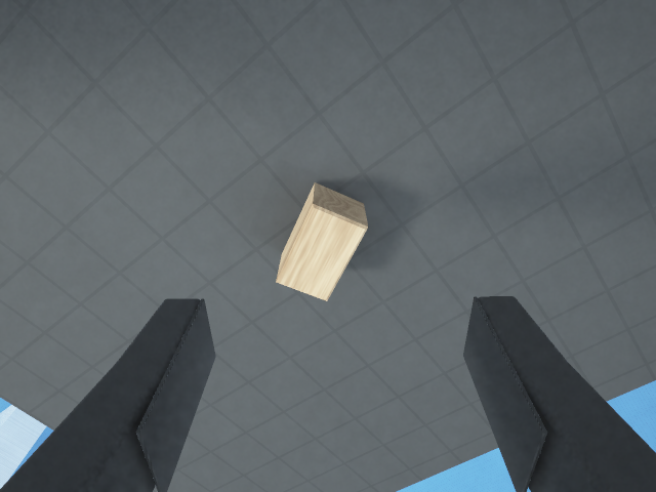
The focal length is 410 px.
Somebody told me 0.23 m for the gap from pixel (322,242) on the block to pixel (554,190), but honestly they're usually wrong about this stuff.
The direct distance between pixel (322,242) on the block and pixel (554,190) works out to 0.1 m.
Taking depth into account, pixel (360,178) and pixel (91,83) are 0.11 m apart.
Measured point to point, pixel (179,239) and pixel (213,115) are 0.06 m apart.
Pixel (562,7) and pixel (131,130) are 0.17 m apart.
